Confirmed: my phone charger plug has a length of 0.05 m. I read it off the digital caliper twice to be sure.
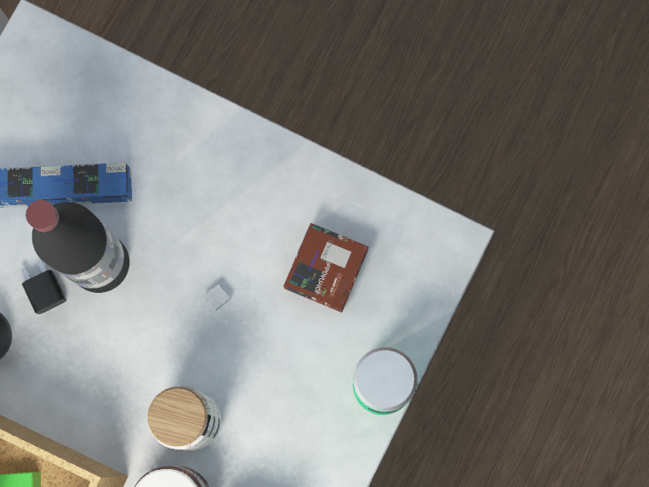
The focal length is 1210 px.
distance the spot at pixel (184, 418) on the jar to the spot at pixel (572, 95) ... 1.13 m
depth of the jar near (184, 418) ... 1.36 m
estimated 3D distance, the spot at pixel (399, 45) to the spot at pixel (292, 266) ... 0.83 m
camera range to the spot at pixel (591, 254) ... 2.14 m
